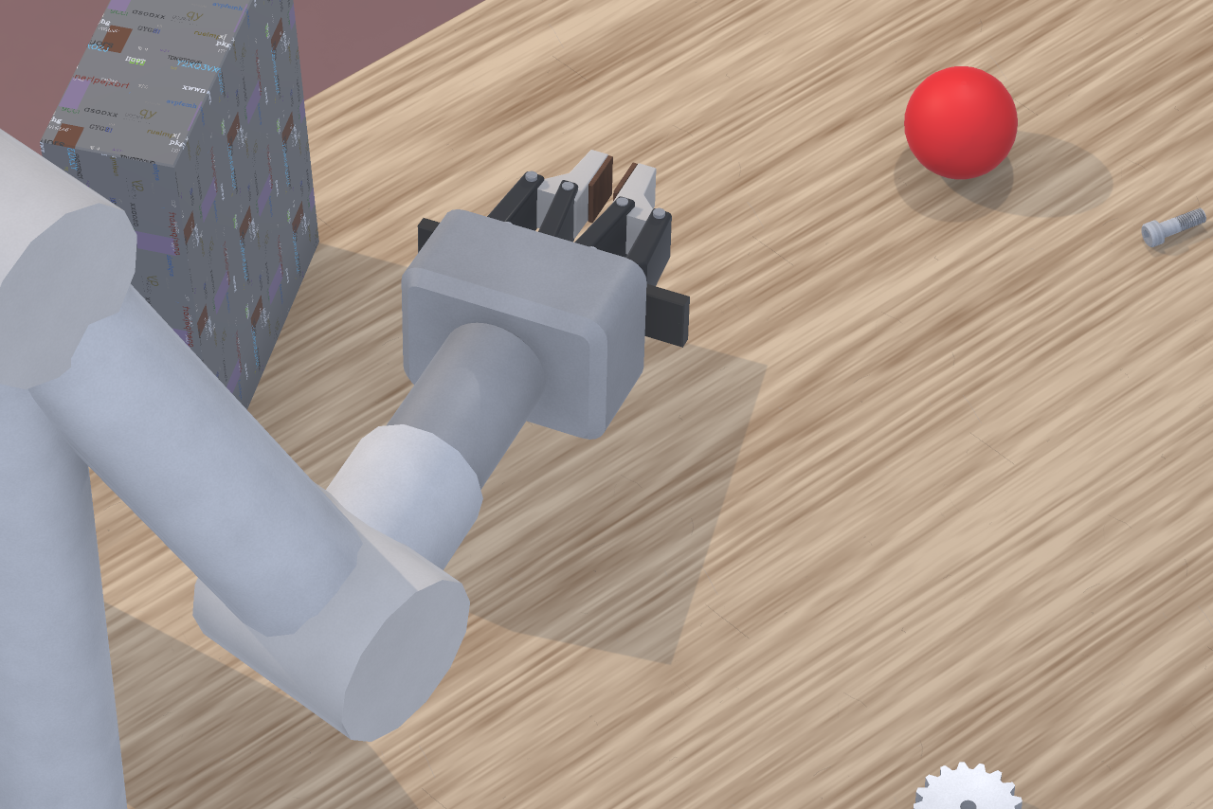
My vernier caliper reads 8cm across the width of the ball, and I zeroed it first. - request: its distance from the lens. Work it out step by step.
True span = 8.0 cm, as given
Edge pixels: (920, 162), (1000, 82)
Span in pixels = sqrt((1000 - 920)**2 + (162 - 82)**2) = 113 px
Focal length ~ 3980 px
Depth = focal length * true span / span in pixels = 3980 * 8.0 / 113 = 281.8 cm
